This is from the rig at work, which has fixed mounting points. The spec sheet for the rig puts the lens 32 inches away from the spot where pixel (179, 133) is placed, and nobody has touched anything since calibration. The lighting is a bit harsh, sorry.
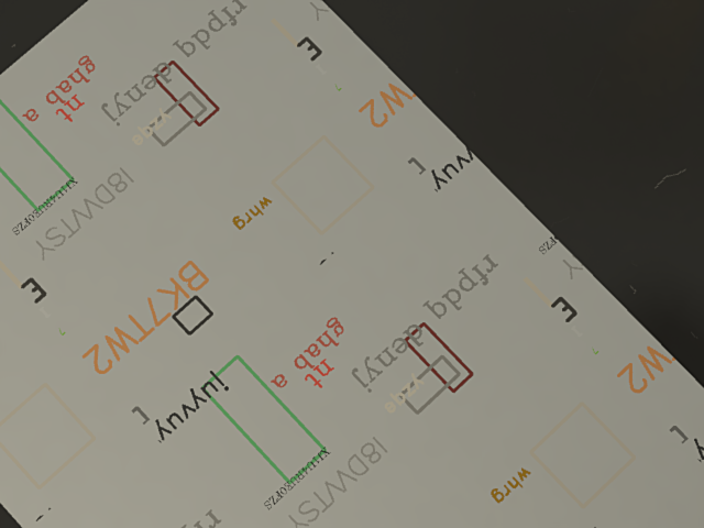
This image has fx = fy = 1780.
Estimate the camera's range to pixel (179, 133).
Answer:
32 inches
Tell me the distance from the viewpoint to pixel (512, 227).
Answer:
~31.7 inches
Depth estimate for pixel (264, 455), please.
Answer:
~30.7 inches
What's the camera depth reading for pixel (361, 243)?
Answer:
~31.6 inches
